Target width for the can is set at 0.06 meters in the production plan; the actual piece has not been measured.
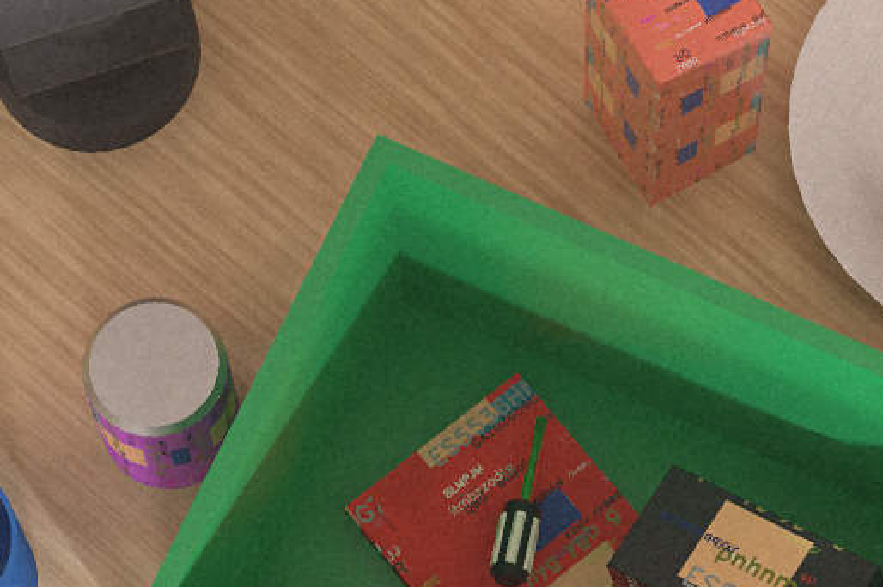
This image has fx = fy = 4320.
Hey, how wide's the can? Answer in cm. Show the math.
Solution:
Depth ≈ 219.0 cm
Edges: (95, 415), (229, 370)
Apparent span = √((229 - 95)² + (415 - 370)²) = 141 px
Physical span = depth × apparent span / focal length = 219.0 × 141 / 4320 = 7.1 cm
